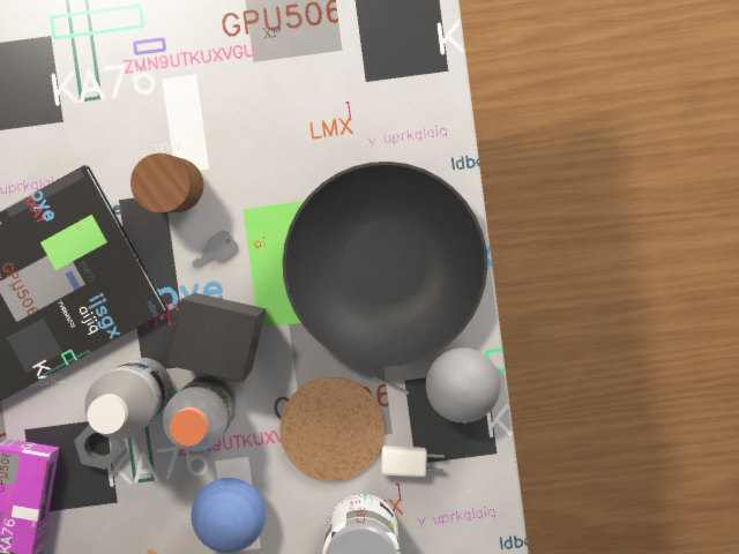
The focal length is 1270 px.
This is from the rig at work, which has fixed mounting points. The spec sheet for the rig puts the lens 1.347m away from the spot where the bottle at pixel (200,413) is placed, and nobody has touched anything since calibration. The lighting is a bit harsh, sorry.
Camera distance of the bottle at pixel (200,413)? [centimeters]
134.7 cm.
